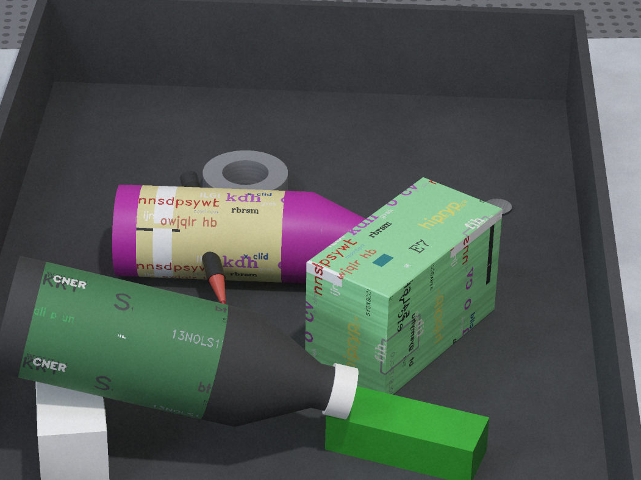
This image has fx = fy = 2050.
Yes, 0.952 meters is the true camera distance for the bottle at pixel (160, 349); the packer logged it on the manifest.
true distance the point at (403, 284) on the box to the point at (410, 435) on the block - 0.077 meters
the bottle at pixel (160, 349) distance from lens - 0.952 meters
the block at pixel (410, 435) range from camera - 0.985 meters
